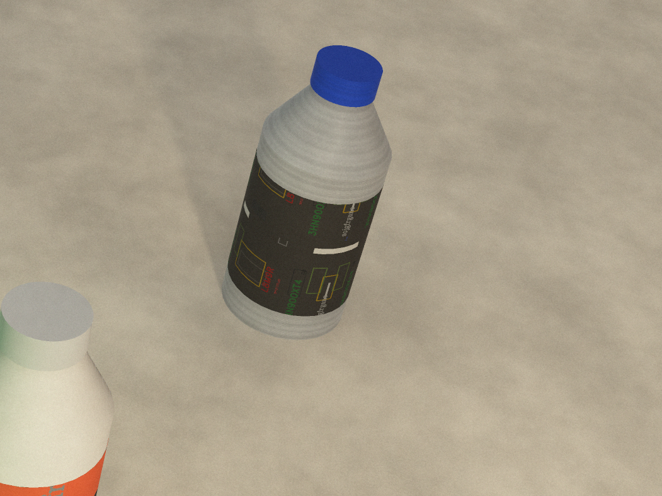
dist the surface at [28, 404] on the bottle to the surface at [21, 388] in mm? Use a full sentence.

In the real scene, the surface at [28, 404] on the bottle and the surface at [21, 388] are separated by 6 mm, point to point.

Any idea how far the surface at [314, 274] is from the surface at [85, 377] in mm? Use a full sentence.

A straight line from the surface at [314, 274] to the surface at [85, 377] would be 215 mm long.

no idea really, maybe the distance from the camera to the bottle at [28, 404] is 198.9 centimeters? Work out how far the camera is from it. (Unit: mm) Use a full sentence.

Along the camera's viewing axis, the bottle at [28, 404] is 521 mm out.

